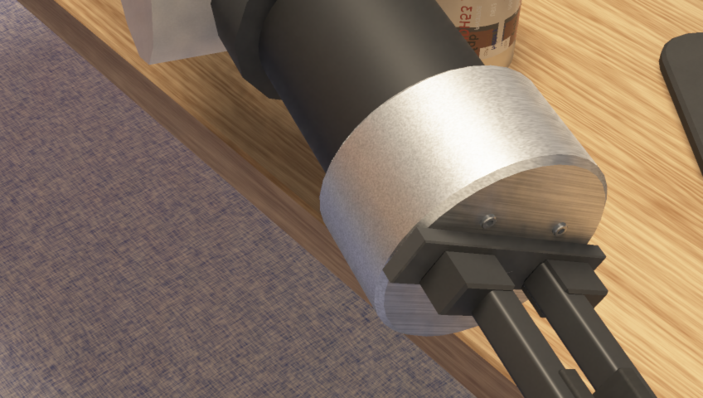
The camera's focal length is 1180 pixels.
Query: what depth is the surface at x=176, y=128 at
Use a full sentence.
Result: Relative to the camera, the surface at x=176, y=128 sits at a depth of 618mm.
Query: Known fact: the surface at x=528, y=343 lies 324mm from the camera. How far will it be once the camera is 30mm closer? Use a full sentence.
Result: That would be 294mm.
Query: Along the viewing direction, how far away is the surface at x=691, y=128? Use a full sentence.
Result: Along the camera's viewing axis, the surface at x=691, y=128 is 585mm out.
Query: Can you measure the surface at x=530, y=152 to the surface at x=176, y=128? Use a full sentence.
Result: The direct distance between the surface at x=530, y=152 and the surface at x=176, y=128 works out to 317mm.
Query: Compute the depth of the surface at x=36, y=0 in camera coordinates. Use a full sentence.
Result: Along the camera's viewing axis, the surface at x=36, y=0 is 691mm out.
